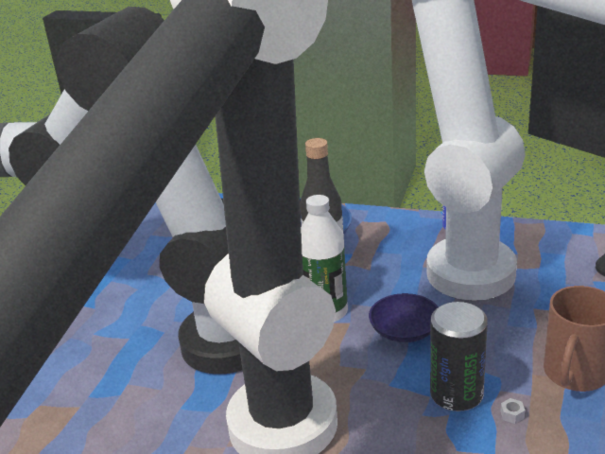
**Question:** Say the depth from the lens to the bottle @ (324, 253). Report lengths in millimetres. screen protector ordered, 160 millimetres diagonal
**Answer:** 1074 millimetres

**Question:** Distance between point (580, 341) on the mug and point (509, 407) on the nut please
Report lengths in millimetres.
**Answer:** 116 millimetres

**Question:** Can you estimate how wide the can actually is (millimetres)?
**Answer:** 64 millimetres

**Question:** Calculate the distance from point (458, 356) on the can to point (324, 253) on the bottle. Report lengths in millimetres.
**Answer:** 247 millimetres

